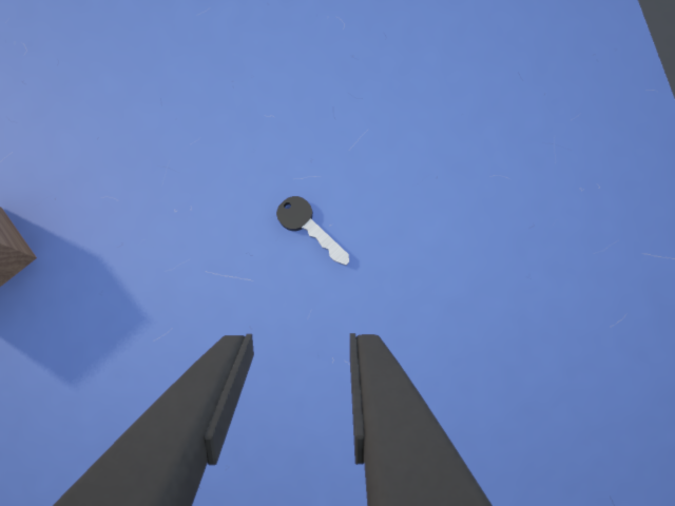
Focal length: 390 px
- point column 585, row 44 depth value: 23.7 centimetres
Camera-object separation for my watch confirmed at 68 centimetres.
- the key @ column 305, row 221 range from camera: 20.9 centimetres
